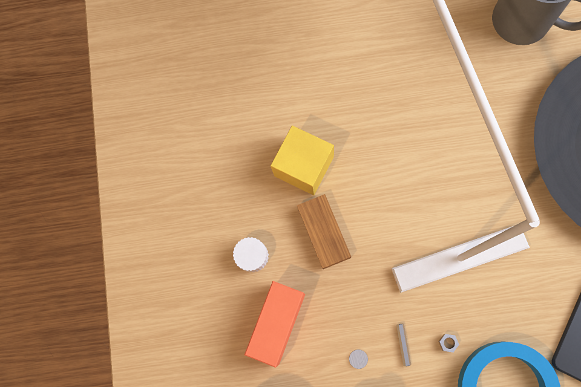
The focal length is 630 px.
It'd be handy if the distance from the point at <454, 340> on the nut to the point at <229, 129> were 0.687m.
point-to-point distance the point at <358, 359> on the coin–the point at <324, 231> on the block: 0.154m
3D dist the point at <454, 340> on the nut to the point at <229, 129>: 0.374m
